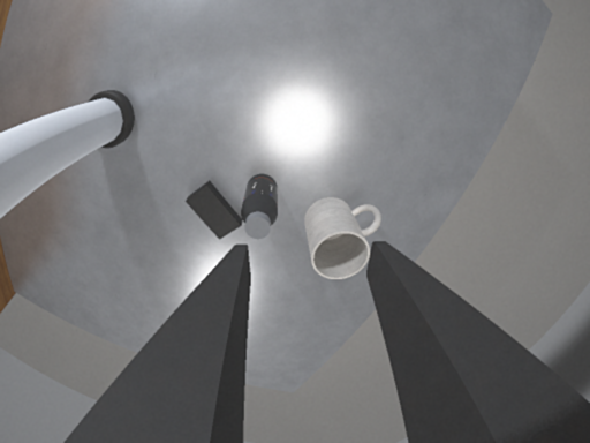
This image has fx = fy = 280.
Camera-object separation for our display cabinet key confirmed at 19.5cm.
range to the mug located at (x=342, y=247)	45.1cm
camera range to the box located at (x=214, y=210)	42.1cm
